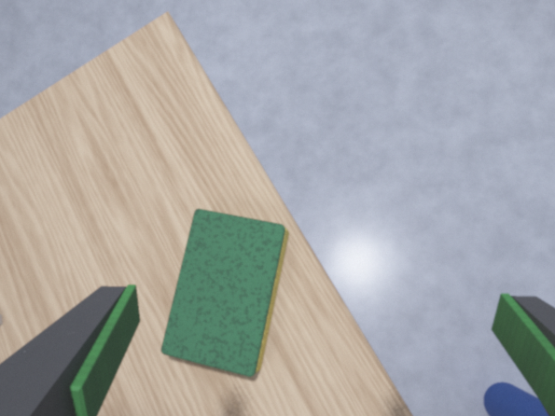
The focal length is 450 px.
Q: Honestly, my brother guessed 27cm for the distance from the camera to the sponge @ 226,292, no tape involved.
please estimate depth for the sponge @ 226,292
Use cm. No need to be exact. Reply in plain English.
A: Its depth is about 30cm.
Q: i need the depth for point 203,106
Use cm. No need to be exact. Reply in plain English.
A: Roughly 36cm.
